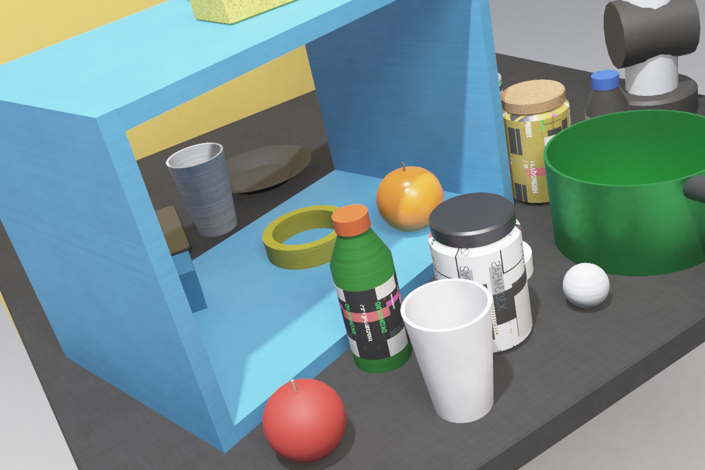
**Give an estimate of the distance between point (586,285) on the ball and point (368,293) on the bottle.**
0.192 metres

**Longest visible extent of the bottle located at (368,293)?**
0.151 metres

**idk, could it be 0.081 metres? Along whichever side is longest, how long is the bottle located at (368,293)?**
0.151 metres

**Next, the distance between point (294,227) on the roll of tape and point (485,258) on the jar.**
0.329 metres

